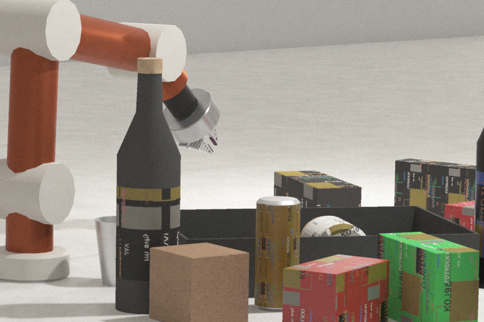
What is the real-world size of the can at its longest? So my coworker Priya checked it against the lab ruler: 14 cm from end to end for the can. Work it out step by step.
Real size ≈ 14.0 cm (from the question)
Answer: 14.0 cm
